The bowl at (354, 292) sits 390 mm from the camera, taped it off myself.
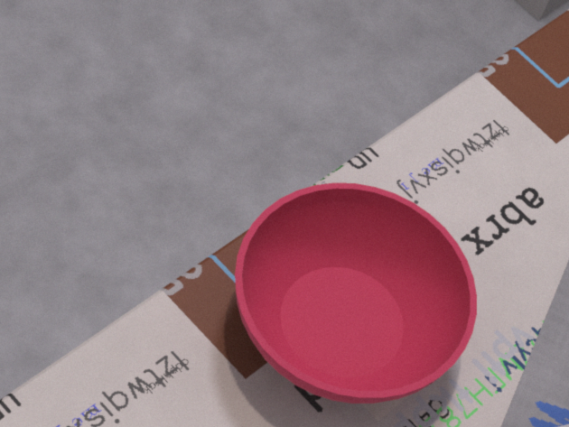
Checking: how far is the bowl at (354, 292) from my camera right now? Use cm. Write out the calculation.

Depth = 39.0 cm (given)
So the depth is 39.0 cm.
